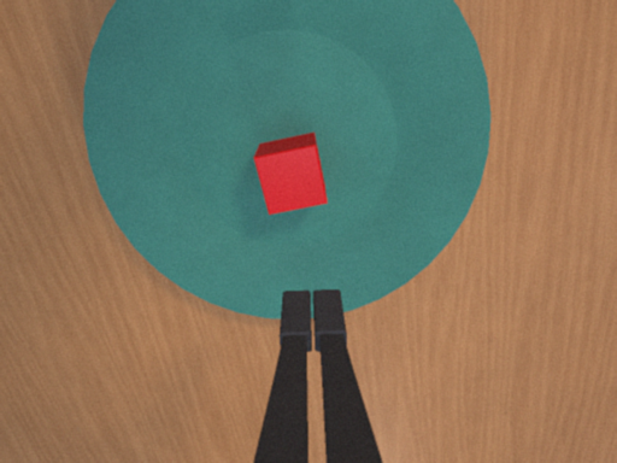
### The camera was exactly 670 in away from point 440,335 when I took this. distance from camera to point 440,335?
About 12.1 in, going by the photo. Is 670 in a typo?

